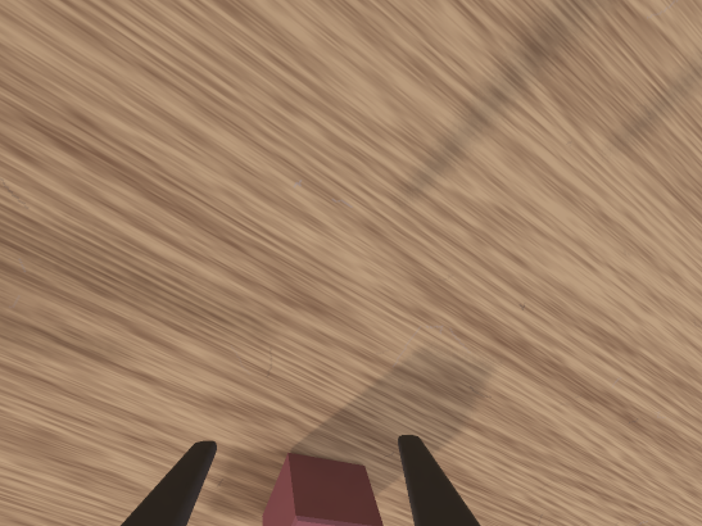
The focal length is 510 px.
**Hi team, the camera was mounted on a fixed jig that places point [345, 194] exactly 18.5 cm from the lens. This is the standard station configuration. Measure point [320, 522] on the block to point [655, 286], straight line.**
17.4 cm

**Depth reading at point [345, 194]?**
18.5 cm

